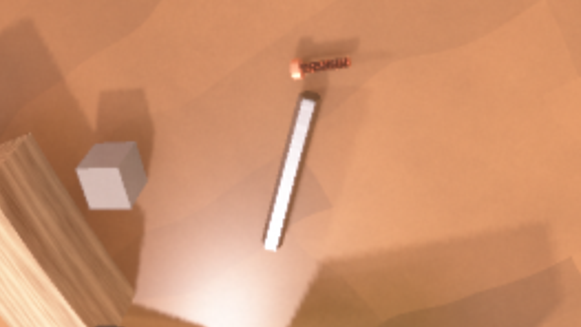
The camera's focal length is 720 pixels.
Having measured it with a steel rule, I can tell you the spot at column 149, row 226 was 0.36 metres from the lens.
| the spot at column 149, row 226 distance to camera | 0.36 metres |
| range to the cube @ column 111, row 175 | 0.32 metres |
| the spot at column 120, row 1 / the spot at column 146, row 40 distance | 0.02 metres |
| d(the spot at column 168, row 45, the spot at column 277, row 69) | 0.05 metres |
